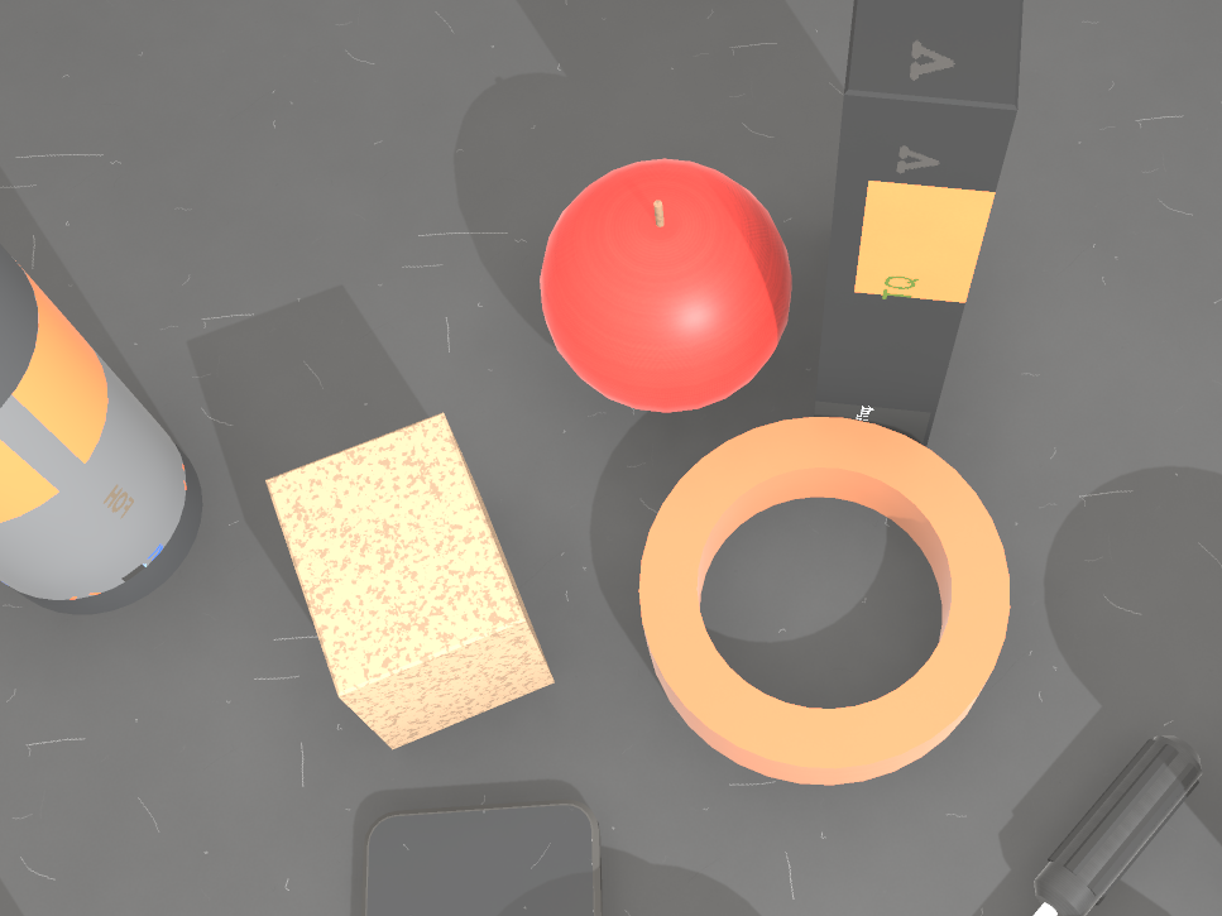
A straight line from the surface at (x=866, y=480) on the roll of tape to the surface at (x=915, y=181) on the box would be 13.4cm long.
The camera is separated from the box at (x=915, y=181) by 33.9cm.
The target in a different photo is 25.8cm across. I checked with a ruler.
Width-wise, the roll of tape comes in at 10.9cm.
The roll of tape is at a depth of 45.5cm.
